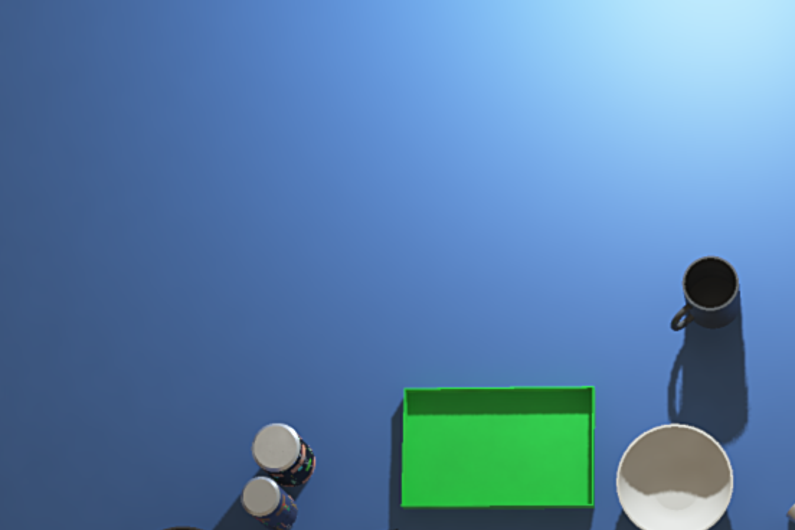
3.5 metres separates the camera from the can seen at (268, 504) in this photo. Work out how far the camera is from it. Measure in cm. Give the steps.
Distance ≈ 350.0 cm (given)
No estimate is needed, so the answer is 350.0 cm.
